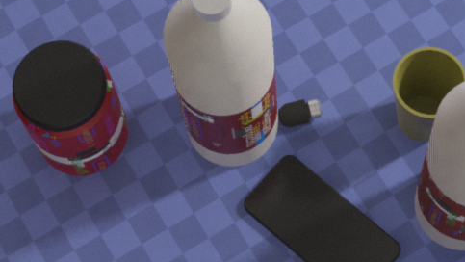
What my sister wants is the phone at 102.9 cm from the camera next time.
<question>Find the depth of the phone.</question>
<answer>133.2 cm</answer>
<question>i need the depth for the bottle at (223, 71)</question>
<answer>113.4 cm</answer>
